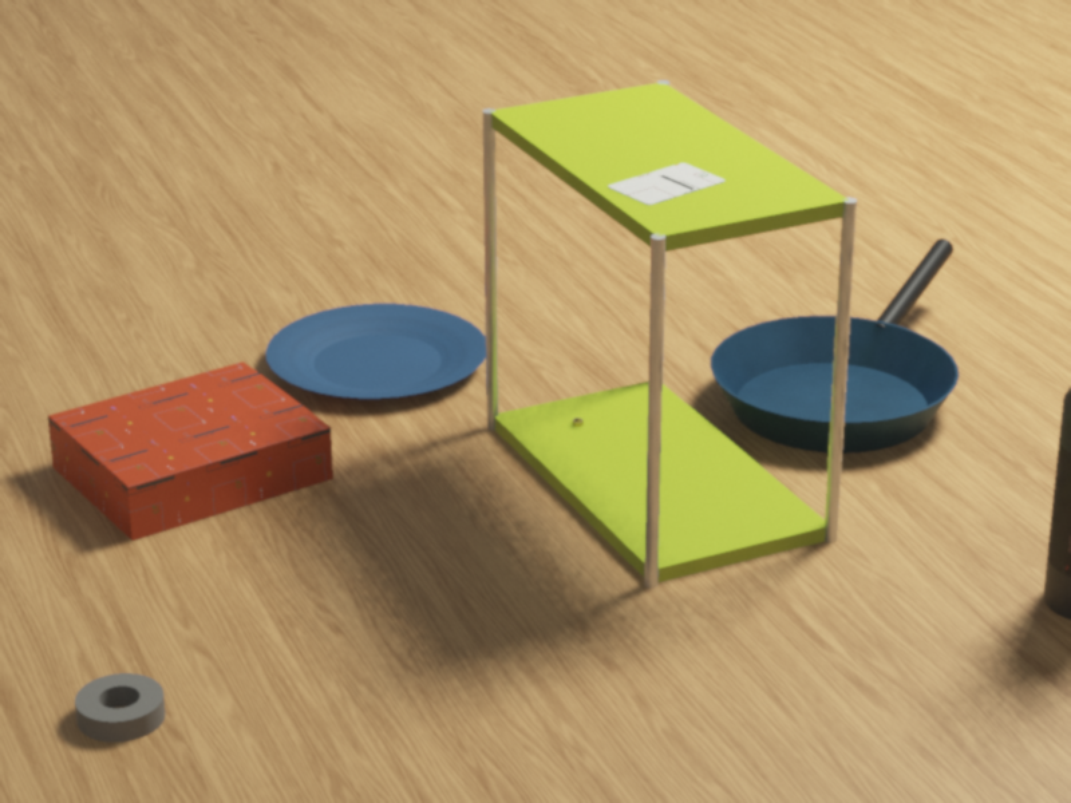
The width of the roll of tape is 0.07 m.
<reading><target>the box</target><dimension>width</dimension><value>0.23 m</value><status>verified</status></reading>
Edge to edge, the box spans 0.23 m.
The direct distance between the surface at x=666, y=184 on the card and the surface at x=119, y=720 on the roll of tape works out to 0.63 m.
